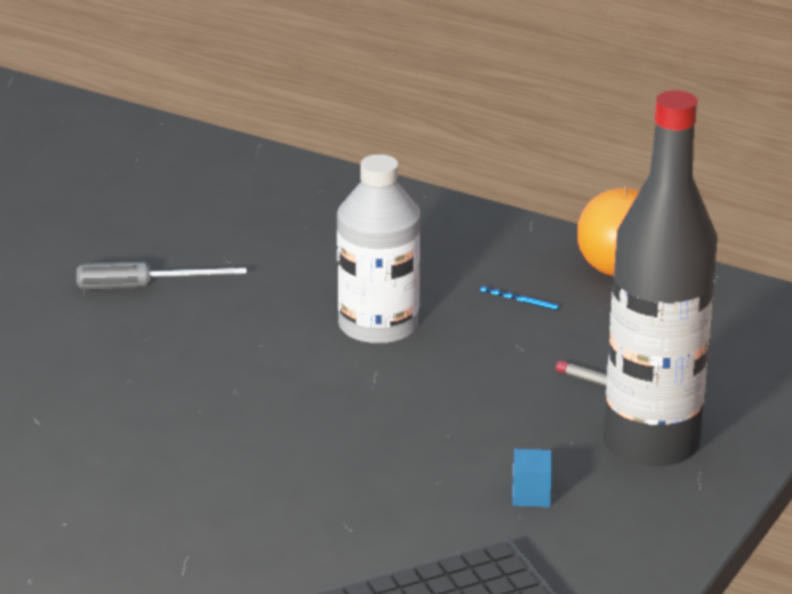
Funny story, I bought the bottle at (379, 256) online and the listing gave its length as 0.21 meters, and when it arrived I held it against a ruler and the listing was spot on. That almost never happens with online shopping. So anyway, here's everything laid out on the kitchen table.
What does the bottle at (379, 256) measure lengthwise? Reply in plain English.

The overall length of the bottle at (379, 256) works out to 0.21 meters.

